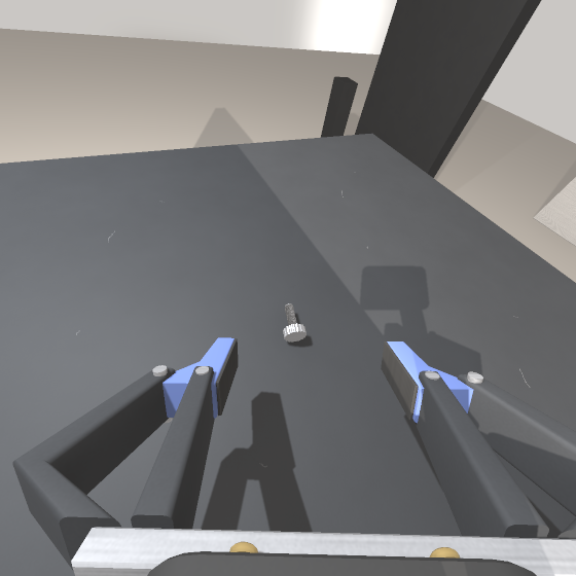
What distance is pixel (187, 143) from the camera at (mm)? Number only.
1813
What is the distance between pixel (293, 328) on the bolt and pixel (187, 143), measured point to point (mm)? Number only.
2043
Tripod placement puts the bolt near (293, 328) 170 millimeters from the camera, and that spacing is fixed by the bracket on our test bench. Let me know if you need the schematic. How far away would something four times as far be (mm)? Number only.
680
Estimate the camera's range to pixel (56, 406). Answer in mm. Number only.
138
